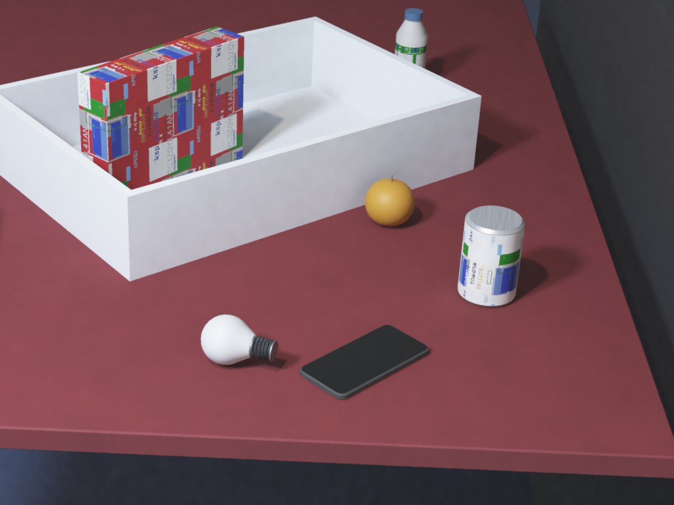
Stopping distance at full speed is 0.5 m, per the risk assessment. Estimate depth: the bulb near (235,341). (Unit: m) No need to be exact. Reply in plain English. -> Close to 1.5 m.
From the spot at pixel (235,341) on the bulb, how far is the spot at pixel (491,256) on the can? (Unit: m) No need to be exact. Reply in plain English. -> My estimate is 0.3 m.
